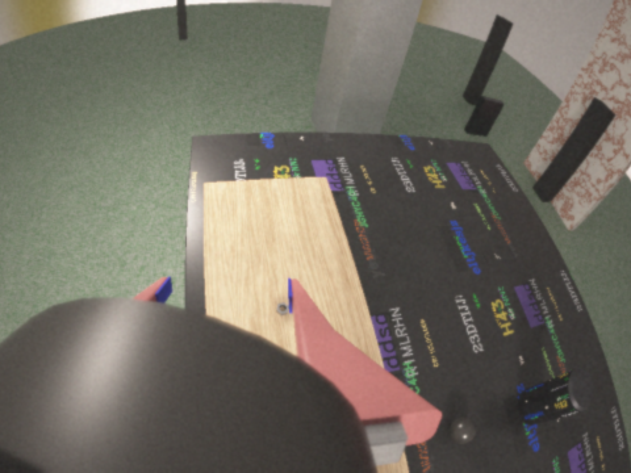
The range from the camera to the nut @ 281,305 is 0.45 m.
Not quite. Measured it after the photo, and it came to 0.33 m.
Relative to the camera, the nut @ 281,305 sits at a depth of 0.33 m.
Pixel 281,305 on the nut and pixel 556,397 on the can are 0.32 m apart.
